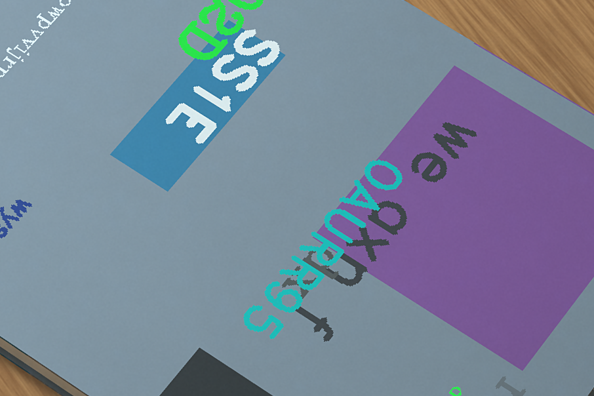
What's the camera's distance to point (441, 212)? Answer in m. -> 0.755 m
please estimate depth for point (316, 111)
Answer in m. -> 0.77 m
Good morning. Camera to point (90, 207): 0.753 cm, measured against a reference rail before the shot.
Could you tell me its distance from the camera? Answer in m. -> I think there's been a mix-up: it looks like 0.753 m, not 0.753 cm.
